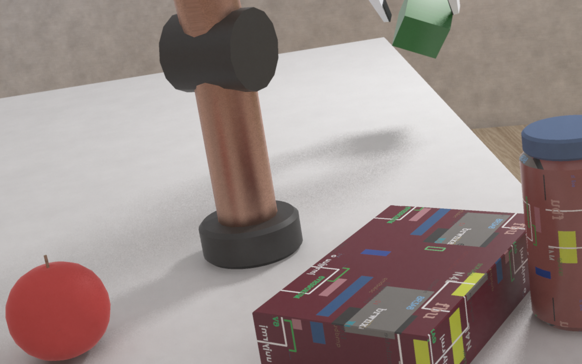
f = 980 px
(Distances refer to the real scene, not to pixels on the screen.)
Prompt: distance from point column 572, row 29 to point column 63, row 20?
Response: My estimate is 187.3 centimeters.

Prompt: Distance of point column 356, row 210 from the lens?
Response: Looks like 100.5 centimeters.

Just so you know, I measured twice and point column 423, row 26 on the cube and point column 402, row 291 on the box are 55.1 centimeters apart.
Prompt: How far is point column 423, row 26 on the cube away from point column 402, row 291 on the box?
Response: The answer is 55.1 centimeters.

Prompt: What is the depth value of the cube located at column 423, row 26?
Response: That's 113.4 centimeters.

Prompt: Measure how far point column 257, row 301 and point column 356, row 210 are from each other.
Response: Straight line: 20.2 centimeters.

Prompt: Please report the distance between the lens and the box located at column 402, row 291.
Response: The depth is 65 centimeters.

